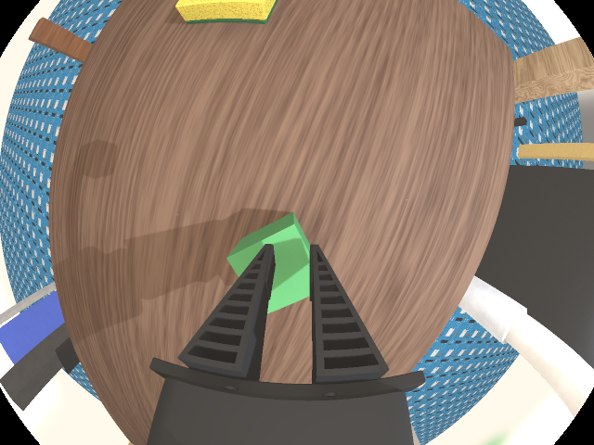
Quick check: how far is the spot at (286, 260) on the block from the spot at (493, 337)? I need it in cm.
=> My estimate is 271.8 centimetres.
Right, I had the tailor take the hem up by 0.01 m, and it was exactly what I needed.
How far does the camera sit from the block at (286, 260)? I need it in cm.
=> Looks like 13.9 centimetres.
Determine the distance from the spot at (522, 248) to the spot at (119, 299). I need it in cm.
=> Around 146.4 centimetres.
